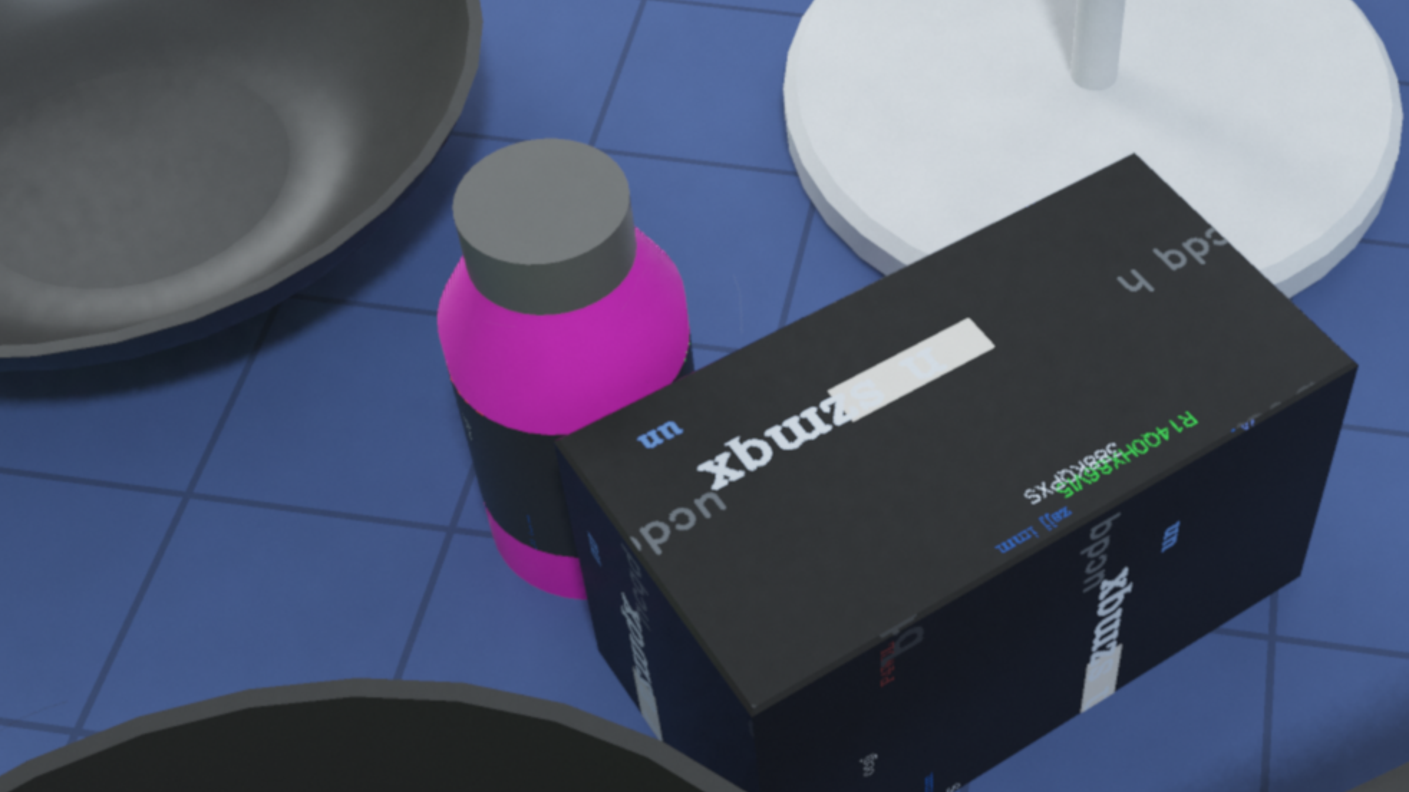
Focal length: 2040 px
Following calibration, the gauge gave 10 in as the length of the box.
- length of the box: 10 in
